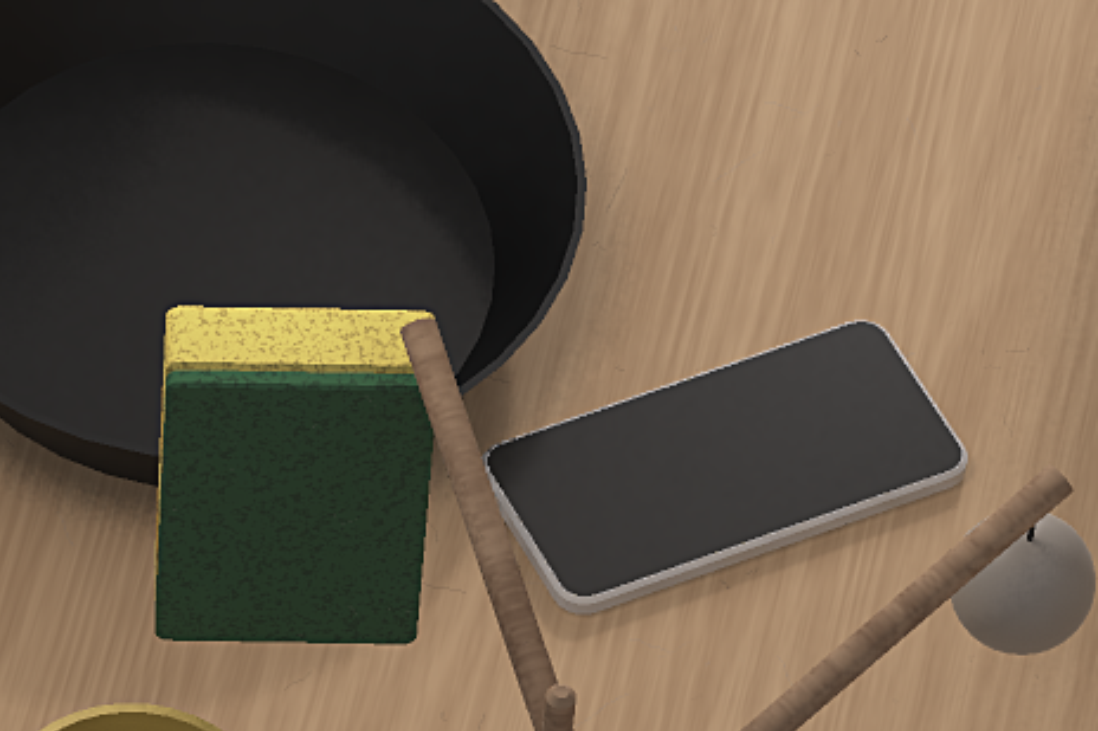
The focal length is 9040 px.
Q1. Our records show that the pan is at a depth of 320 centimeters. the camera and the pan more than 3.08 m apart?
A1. yes

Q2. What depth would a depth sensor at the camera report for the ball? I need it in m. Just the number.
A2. 2.62

